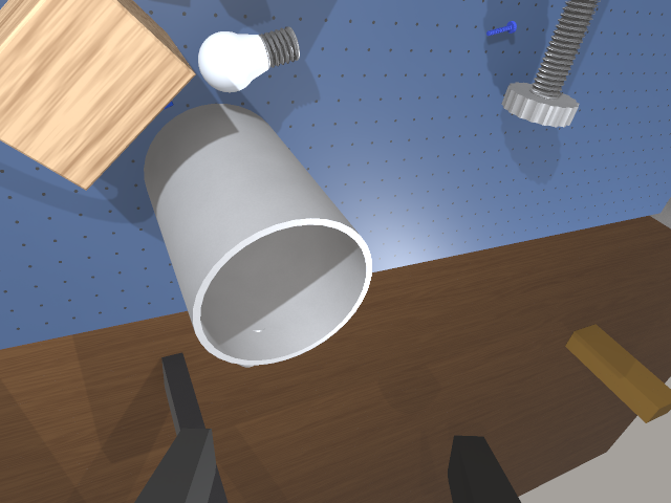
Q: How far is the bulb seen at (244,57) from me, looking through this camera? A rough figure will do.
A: 23 centimetres.
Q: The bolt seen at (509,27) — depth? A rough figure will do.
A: 31 centimetres.
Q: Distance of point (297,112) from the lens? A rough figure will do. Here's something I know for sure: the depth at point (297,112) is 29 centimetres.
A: 29 centimetres.
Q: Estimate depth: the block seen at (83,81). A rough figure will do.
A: 18 centimetres.
